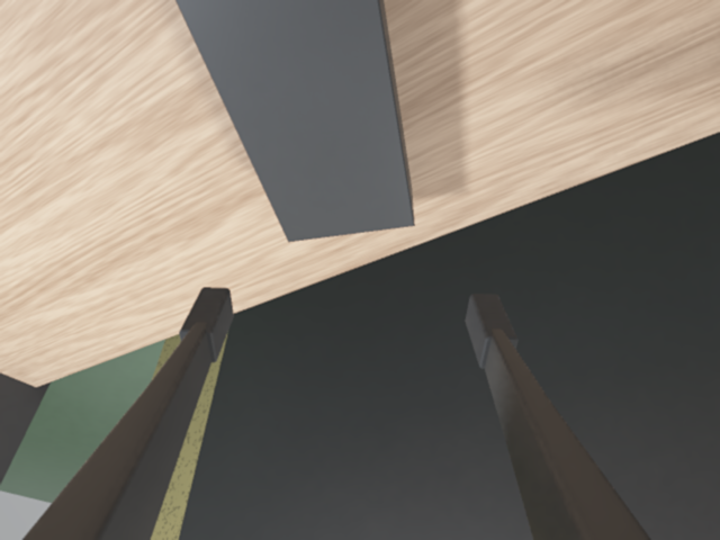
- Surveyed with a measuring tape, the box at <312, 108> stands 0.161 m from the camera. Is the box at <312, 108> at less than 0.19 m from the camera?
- Yes
